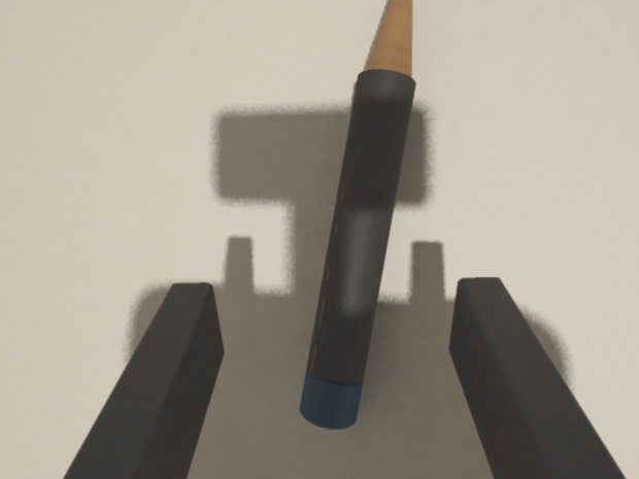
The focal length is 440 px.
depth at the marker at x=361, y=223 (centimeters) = 11
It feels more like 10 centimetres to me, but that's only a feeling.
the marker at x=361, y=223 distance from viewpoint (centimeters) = 11
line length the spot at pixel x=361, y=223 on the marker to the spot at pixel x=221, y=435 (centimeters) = 8.1
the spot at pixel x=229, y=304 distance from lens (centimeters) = 13.8
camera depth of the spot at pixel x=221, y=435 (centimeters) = 13.7
